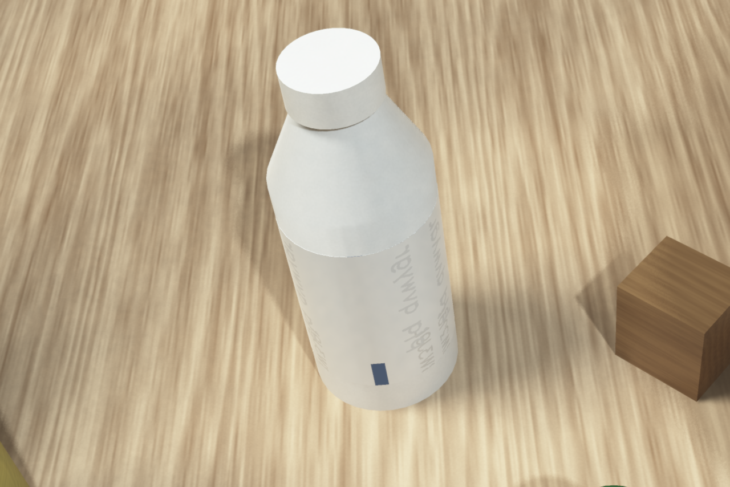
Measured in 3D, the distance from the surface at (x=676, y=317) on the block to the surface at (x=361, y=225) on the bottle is 0.11 m.
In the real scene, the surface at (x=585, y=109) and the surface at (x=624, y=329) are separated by 0.14 m, point to point.
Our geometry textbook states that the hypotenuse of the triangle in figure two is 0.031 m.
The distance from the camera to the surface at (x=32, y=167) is 0.53 m.
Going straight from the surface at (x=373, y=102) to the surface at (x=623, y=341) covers 0.14 m.
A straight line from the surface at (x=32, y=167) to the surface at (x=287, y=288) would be 0.15 m long.
